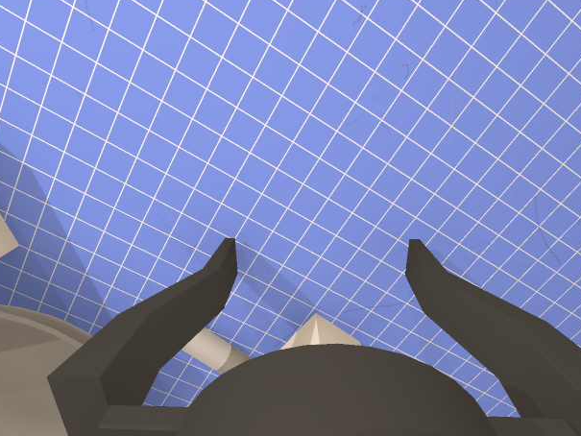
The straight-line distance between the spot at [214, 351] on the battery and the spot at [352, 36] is 154 millimetres.
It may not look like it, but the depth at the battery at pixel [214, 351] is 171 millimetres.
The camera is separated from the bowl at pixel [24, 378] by 187 millimetres.
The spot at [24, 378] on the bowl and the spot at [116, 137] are 147 millimetres apart.
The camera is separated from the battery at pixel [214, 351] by 171 millimetres.
